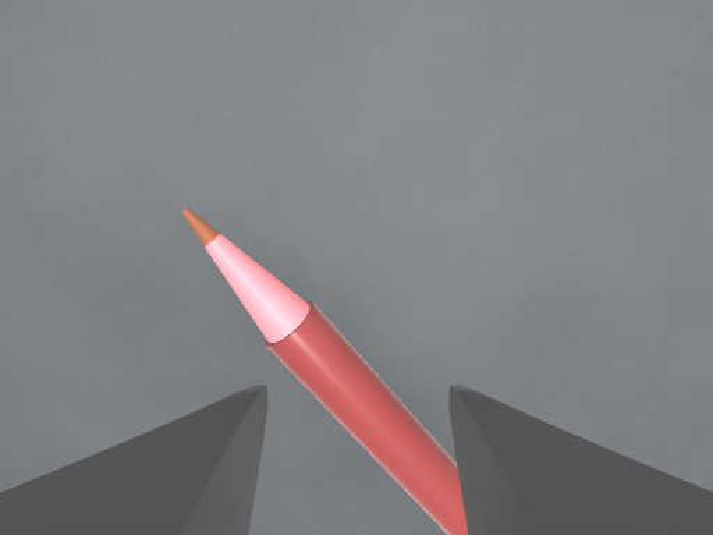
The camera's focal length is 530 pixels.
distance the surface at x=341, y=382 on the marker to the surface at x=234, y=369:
0.026 m
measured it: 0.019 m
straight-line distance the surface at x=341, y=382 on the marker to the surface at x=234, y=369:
0.019 m
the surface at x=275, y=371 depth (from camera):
0.083 m
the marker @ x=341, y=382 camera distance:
0.074 m
